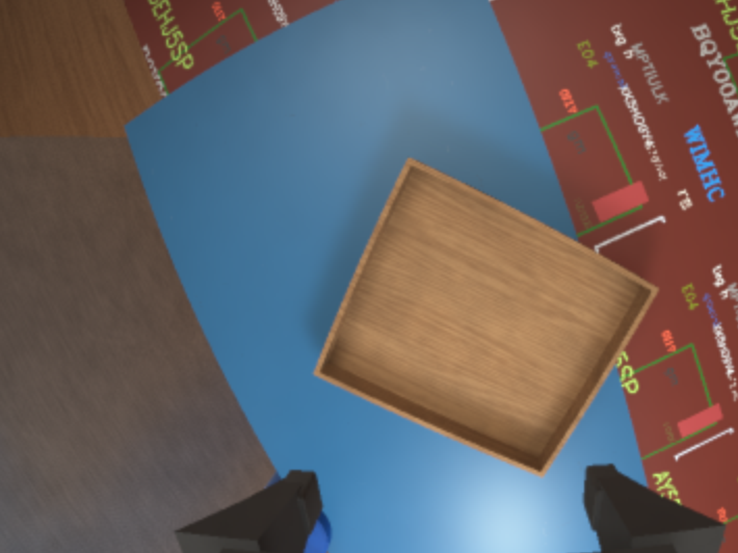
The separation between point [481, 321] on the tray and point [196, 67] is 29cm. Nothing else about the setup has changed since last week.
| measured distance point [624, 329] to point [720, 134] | 16cm |
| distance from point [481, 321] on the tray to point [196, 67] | 29cm |
